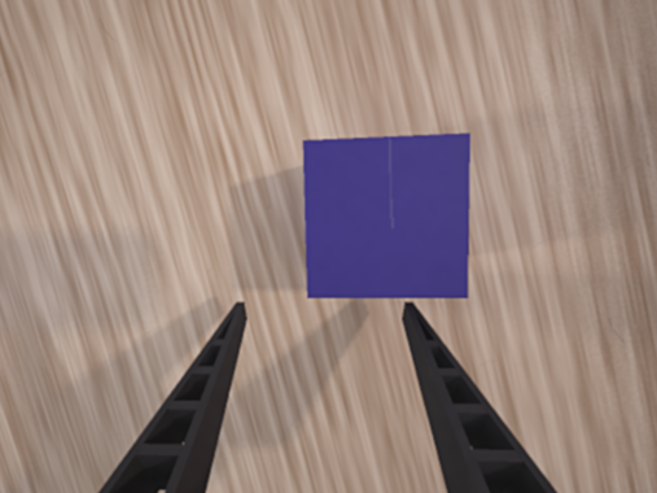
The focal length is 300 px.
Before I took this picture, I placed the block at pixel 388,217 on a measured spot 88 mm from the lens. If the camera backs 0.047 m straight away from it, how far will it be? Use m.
0.135 m

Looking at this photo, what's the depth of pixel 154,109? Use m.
0.129 m

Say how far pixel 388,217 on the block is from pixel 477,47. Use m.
0.094 m

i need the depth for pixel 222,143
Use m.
0.131 m

